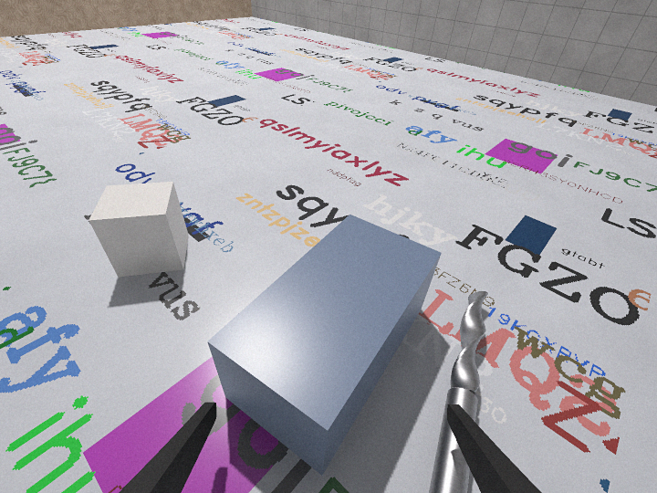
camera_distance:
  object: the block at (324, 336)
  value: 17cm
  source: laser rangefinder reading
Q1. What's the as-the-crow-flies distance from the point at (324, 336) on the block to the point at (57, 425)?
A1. 16cm

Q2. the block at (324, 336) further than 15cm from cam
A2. yes

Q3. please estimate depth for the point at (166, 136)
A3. That's 47cm.

